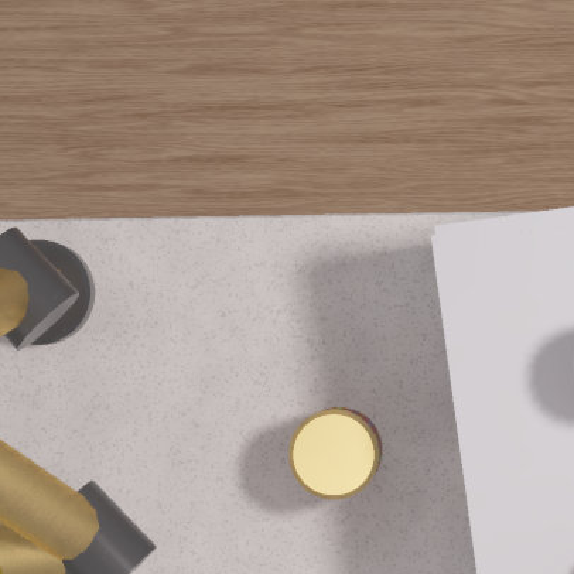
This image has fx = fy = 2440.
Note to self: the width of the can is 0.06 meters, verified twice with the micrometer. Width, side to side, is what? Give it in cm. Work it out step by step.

Actual size = 6.0 cm (from the question)
Answer: 6.0 cm
